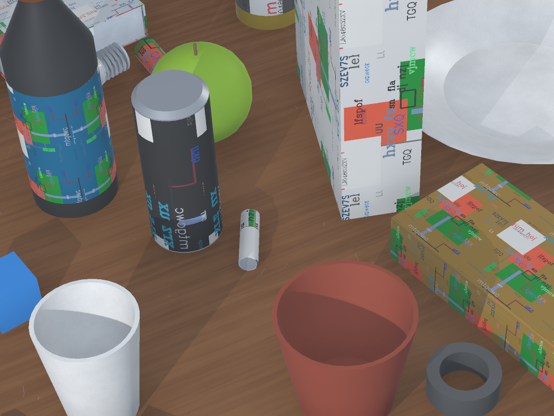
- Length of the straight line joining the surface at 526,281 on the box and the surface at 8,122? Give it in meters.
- Approx. 0.456 meters.
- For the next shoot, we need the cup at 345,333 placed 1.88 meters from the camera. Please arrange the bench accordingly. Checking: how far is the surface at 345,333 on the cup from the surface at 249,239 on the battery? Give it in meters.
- Approx. 0.12 meters.
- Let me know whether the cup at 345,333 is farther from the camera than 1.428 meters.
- No.
